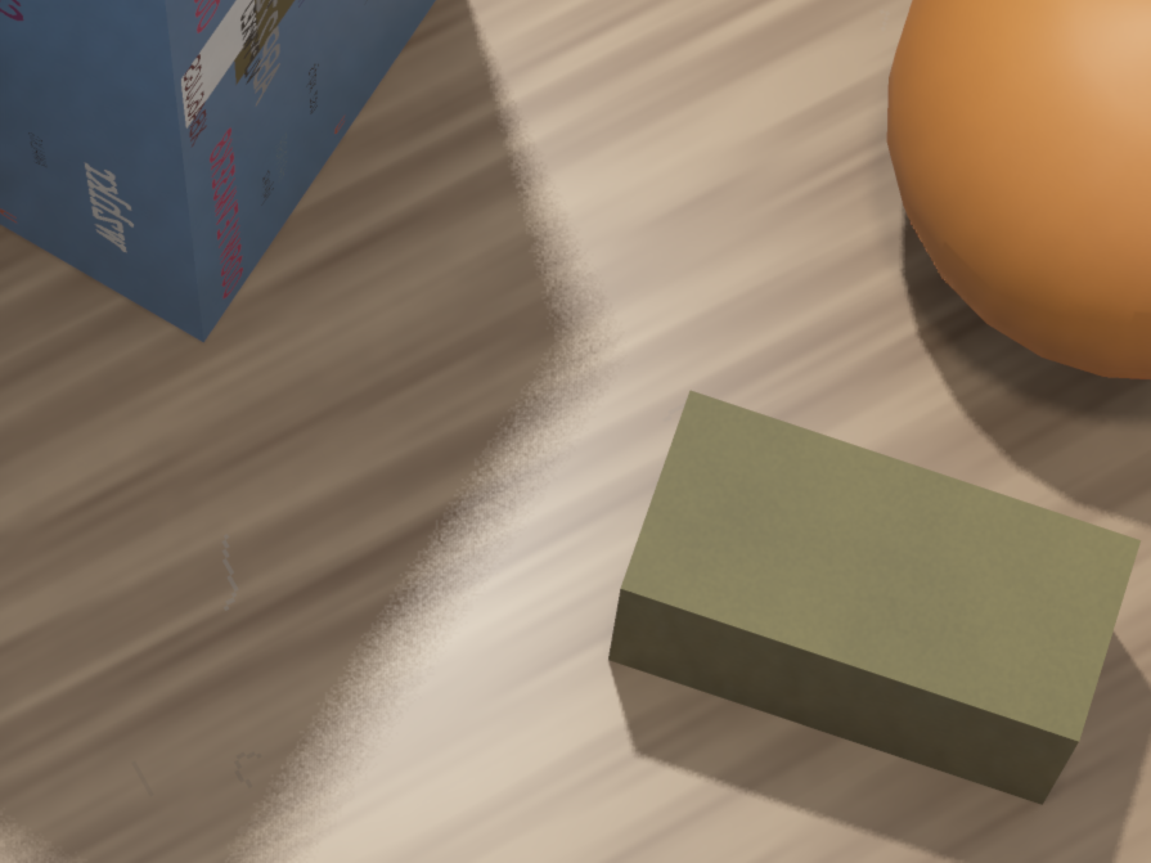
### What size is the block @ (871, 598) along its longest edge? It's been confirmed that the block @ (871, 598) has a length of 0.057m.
0.057m

